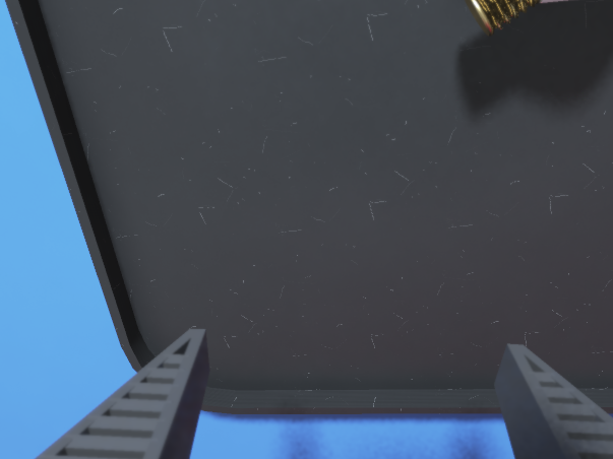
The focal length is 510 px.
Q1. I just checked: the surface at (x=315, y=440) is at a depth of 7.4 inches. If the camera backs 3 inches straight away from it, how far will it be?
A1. 10.4 inches.

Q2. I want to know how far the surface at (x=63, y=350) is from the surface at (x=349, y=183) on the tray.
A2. 4.5 inches.

